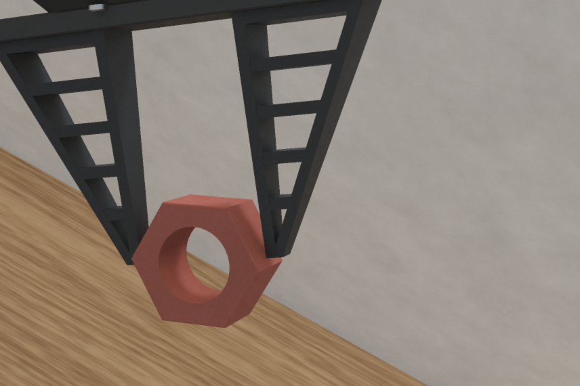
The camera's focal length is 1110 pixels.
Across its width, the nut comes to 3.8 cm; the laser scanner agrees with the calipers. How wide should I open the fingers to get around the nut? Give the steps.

Actual span = 3.8 cm (as stated)
No estimate is needed, so the answer is 3.8 cm.
